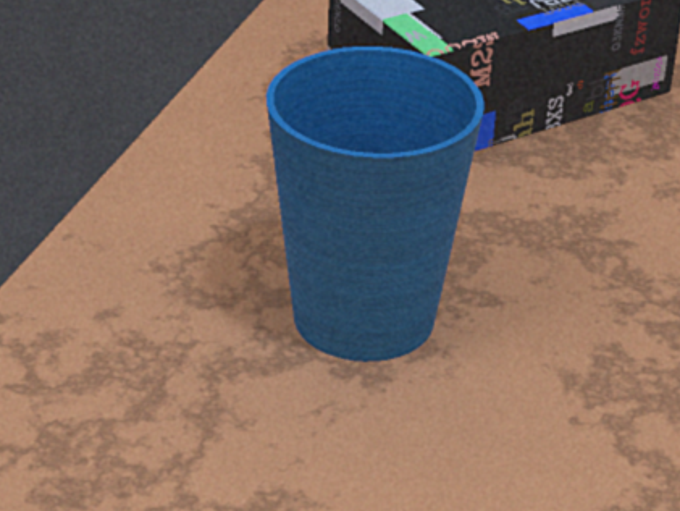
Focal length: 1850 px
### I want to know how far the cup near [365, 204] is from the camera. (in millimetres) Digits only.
736

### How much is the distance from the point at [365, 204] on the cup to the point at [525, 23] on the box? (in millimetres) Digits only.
220

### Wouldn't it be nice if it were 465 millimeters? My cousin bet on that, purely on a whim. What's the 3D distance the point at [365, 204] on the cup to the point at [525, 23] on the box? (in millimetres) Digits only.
220

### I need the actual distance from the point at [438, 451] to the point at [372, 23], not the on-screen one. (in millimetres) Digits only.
265

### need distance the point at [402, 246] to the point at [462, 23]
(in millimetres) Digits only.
199

